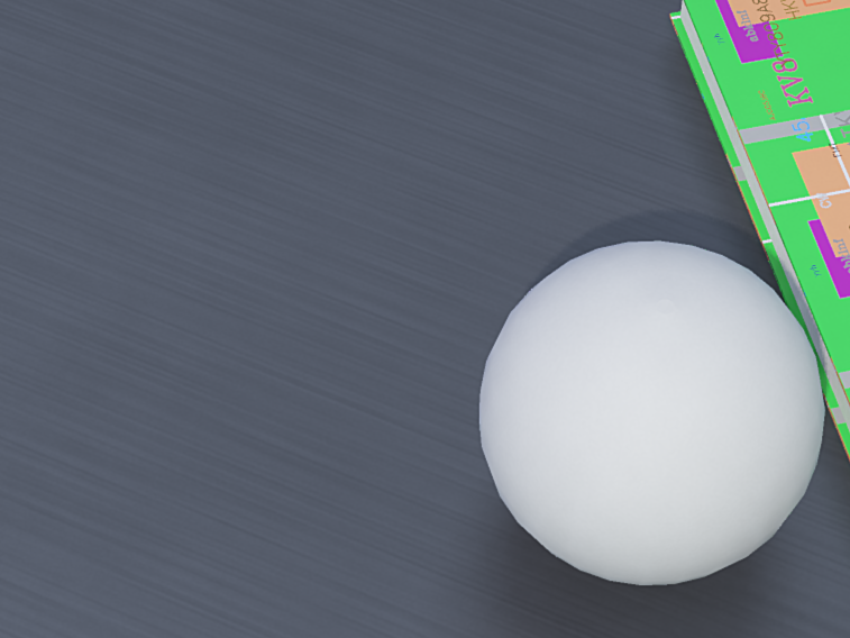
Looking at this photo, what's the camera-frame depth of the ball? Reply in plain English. Somewhere near 23.2 inches.
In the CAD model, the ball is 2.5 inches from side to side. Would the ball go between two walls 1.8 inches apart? No
